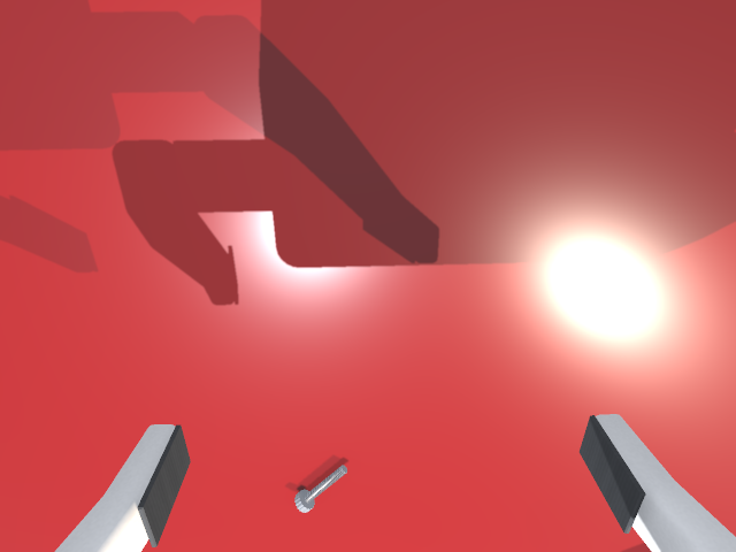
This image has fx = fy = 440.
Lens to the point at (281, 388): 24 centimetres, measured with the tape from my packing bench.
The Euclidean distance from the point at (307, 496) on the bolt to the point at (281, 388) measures 8 centimetres.
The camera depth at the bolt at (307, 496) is 27 centimetres.
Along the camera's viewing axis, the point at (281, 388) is 24 centimetres out.
